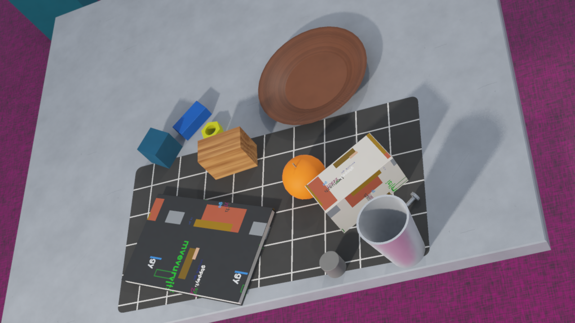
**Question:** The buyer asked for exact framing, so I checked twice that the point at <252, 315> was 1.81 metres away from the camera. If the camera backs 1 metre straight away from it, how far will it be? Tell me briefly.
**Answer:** Going by the figure you gave, it's 2.81 metres.

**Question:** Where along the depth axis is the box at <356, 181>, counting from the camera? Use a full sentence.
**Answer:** The camera is separated from the box at <356, 181> by 1.06 metres.

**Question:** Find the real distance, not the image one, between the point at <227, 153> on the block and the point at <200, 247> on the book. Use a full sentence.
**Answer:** The direct distance between the point at <227, 153> on the block and the point at <200, 247> on the book works out to 0.13 metres.

